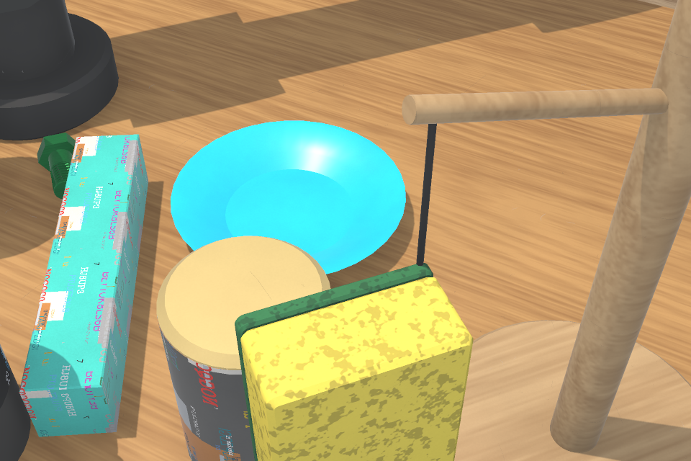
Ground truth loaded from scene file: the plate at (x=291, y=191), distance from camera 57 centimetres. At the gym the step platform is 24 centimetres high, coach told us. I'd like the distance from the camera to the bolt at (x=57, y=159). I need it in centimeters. 56.7 centimetres.
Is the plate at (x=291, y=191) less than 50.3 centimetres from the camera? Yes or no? No.
